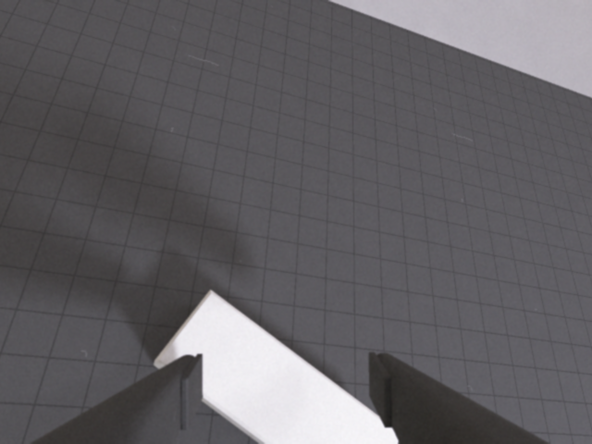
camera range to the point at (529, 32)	205 centimetres
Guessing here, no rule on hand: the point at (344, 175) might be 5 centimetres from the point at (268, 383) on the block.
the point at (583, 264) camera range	31 centimetres
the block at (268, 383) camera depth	16 centimetres
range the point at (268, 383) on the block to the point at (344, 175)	15 centimetres
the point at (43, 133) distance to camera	20 centimetres
